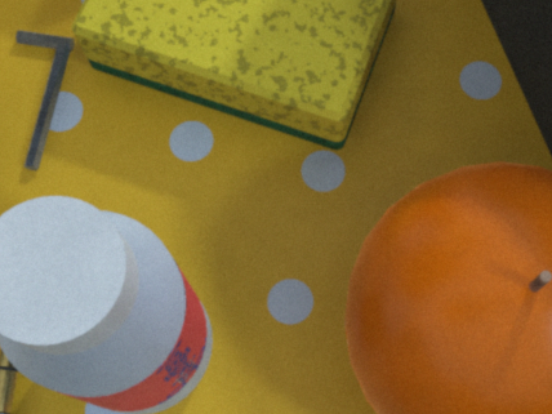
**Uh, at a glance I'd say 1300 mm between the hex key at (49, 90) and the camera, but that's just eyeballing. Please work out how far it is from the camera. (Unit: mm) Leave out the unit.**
285

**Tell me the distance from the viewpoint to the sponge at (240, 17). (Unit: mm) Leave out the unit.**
265

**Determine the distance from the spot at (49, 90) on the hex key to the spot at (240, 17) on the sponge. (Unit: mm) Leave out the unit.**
68

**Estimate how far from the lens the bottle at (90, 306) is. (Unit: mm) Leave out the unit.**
170

